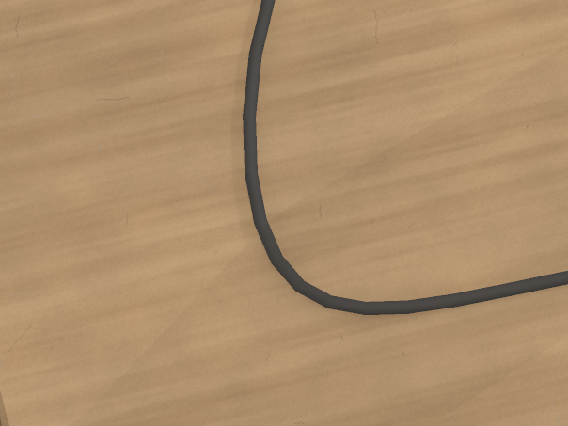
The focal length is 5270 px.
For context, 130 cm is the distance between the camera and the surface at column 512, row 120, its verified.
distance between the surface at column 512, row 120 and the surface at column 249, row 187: 7 cm
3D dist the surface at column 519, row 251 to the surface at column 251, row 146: 7 cm
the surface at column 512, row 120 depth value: 130 cm
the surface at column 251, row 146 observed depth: 130 cm
